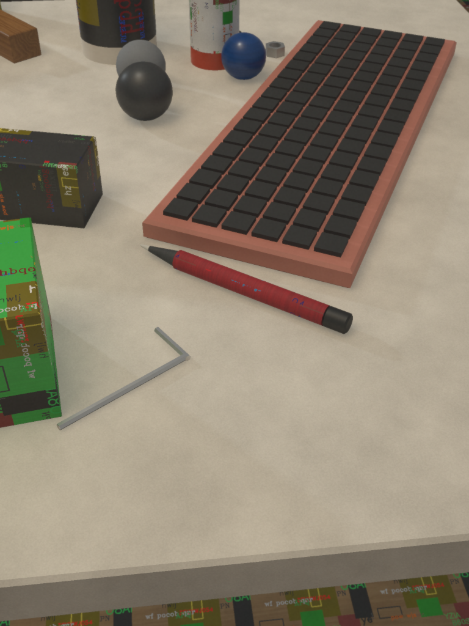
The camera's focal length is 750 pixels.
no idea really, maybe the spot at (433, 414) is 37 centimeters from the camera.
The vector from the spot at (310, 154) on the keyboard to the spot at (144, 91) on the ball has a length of 13 centimeters.
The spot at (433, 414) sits 35 centimeters from the camera.
